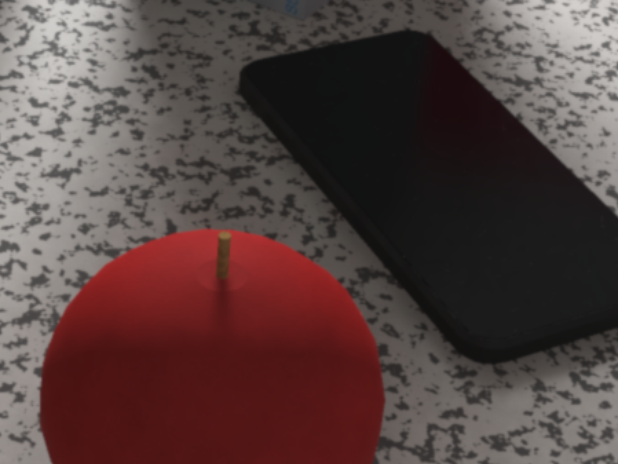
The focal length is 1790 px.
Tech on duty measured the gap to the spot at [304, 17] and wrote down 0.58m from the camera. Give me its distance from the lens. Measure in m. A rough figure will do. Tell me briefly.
The spot at [304, 17] is at a depth of 0.58m.

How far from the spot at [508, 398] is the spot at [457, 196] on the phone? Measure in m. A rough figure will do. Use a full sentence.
Measured point to point, the spot at [457, 196] on the phone and the spot at [508, 398] are 0.07m apart.

